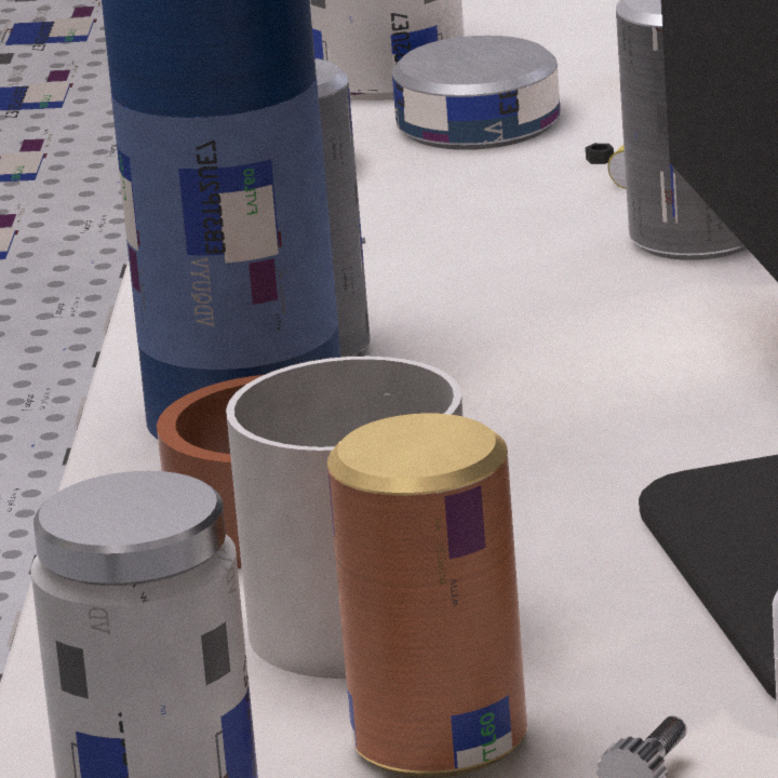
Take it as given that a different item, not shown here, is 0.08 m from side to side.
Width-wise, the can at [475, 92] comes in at 0.08 m.
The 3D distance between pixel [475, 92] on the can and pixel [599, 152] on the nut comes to 0.07 m.
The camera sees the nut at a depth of 2.25 m.
